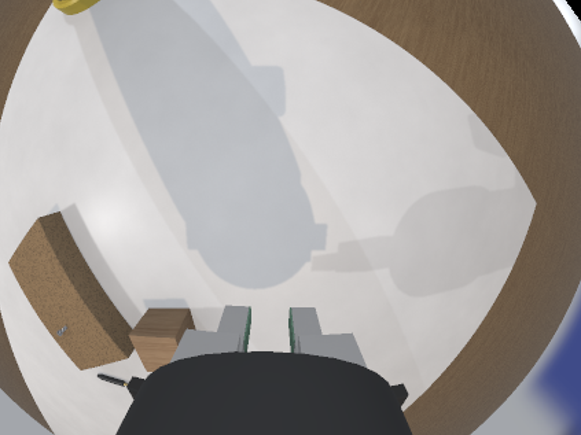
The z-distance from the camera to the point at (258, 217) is 0.151 metres.
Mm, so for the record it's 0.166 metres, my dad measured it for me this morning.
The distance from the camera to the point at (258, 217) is 0.166 metres.
